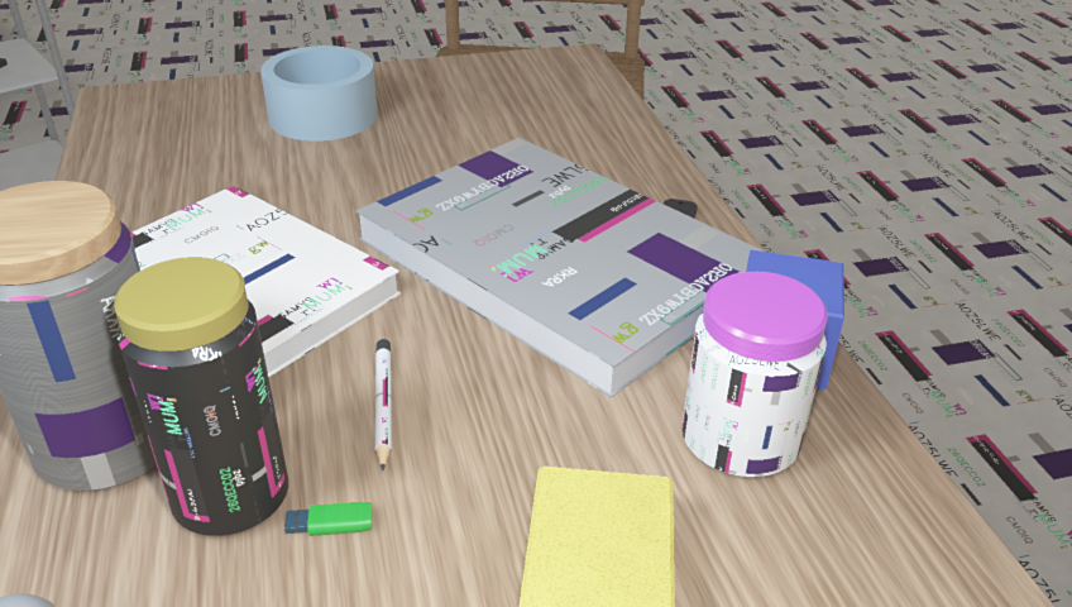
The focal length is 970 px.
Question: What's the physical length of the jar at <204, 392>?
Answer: about 14.1 cm

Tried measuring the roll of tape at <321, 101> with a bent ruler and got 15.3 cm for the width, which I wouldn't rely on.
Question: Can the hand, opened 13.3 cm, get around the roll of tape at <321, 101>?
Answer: yes

